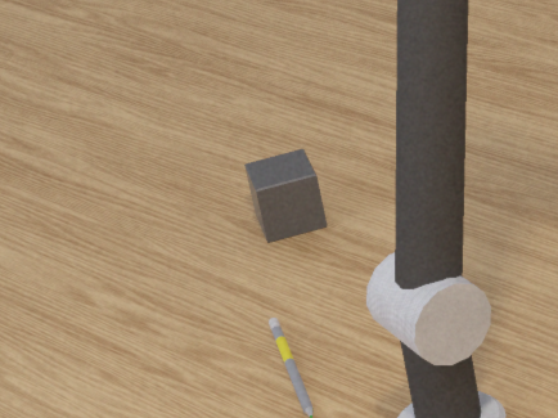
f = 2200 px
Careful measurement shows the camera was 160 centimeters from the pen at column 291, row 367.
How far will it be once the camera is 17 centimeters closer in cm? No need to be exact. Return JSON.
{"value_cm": 143}
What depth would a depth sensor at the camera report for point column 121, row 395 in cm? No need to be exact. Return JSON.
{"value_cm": 162}
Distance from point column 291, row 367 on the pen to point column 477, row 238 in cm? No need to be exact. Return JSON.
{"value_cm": 21}
